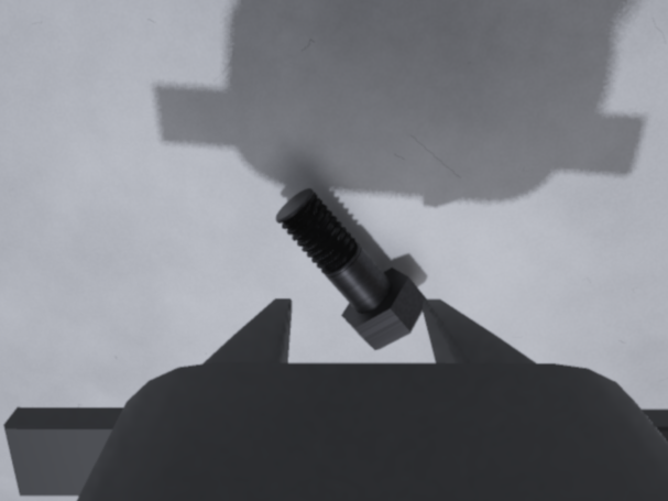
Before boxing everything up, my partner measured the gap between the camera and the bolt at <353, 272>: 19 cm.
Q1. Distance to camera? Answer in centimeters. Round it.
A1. 19

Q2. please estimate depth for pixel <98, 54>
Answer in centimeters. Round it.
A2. 18

